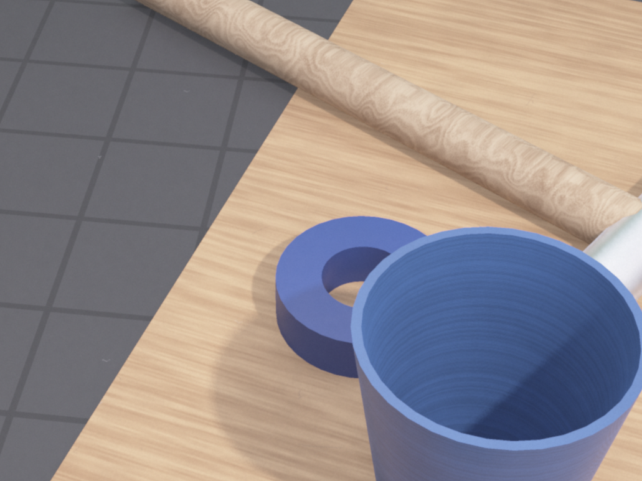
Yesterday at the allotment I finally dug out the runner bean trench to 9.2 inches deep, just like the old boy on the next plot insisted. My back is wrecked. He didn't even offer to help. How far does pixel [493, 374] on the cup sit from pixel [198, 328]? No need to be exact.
5 inches.
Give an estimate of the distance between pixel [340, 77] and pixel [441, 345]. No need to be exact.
7 inches.
